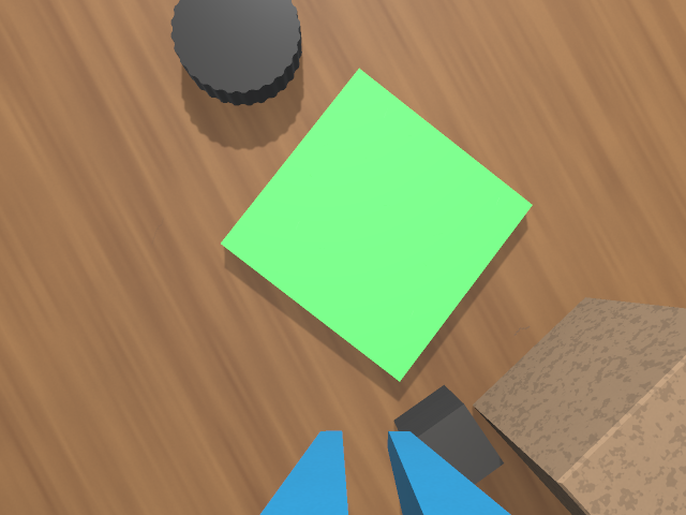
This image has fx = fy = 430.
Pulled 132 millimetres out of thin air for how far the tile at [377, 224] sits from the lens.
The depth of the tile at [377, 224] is 173 millimetres.
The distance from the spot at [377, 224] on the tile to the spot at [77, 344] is 129 millimetres.
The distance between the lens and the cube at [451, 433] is 153 millimetres.
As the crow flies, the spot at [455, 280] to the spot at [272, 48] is 114 millimetres.
